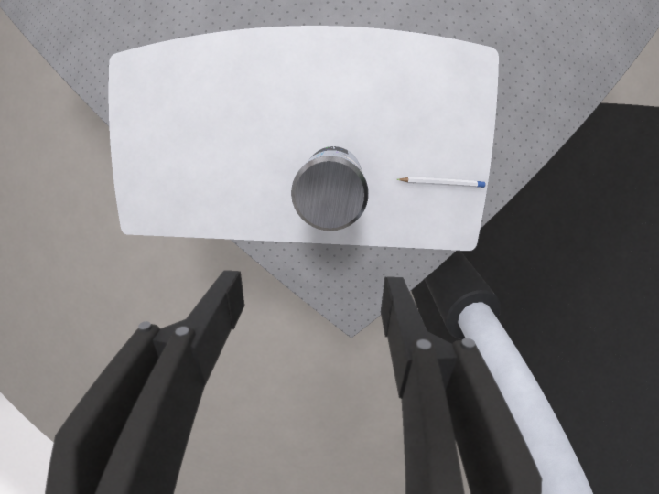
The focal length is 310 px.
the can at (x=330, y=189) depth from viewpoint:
25.9 centimetres
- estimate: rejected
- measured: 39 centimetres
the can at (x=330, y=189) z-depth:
39 centimetres
